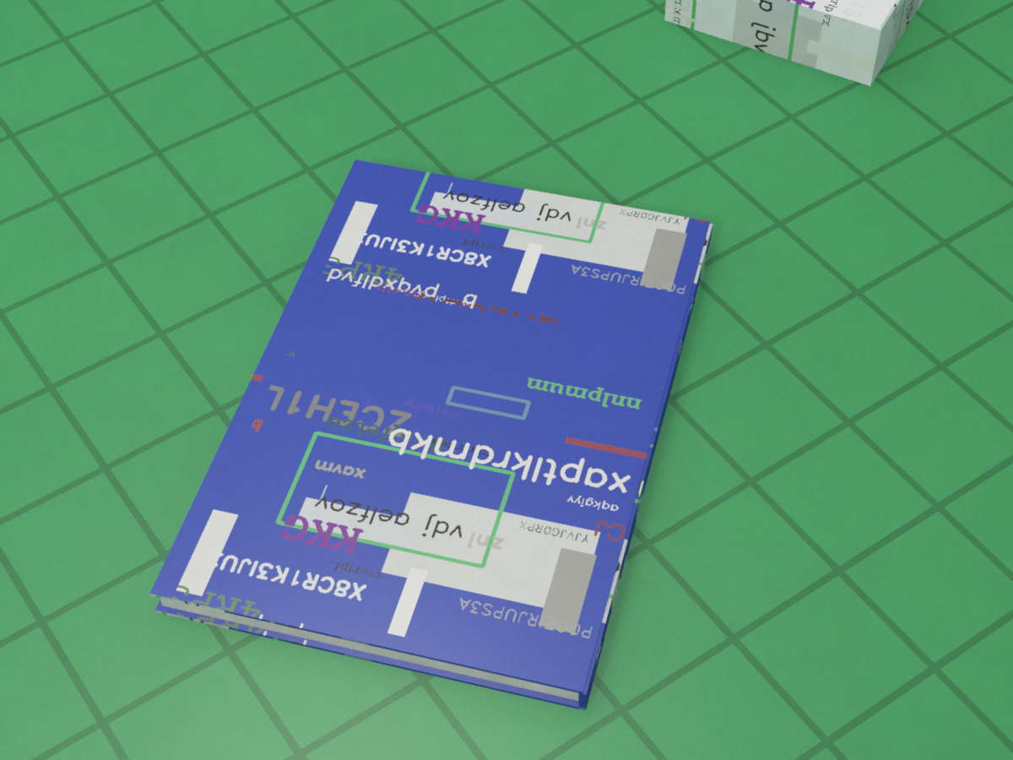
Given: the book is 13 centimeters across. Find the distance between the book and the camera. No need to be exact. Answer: 52 centimeters.
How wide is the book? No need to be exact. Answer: 13 centimeters.
